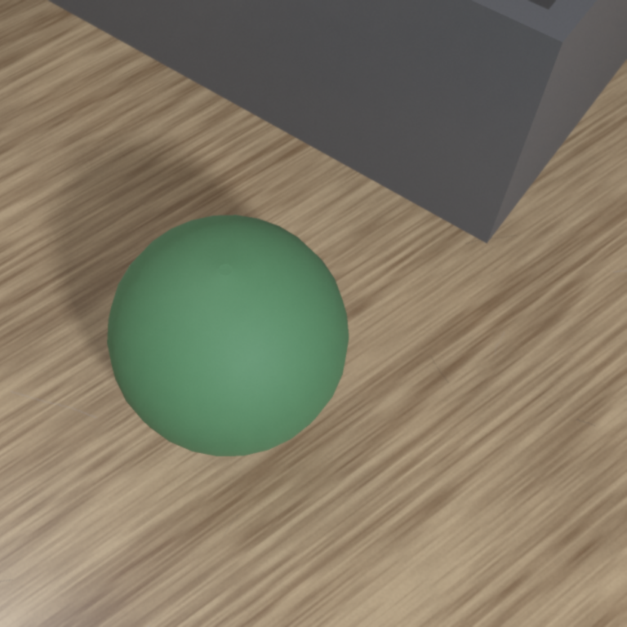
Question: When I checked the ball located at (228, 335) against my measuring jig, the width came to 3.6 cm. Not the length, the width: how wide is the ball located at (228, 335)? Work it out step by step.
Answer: Real size ≈ 3.6 cm (from the question)
Answer: 3.6 cm
